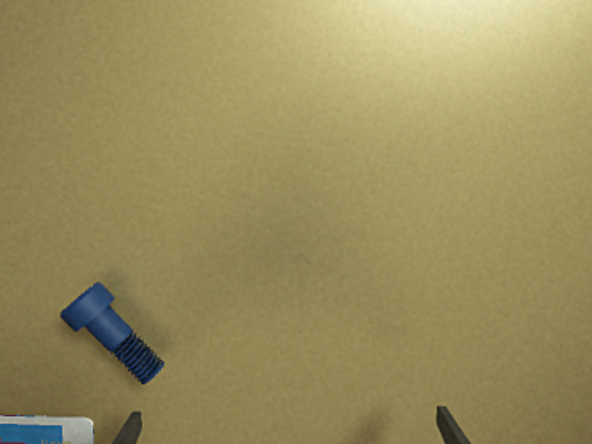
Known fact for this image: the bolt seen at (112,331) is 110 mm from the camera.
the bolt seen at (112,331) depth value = 110 mm
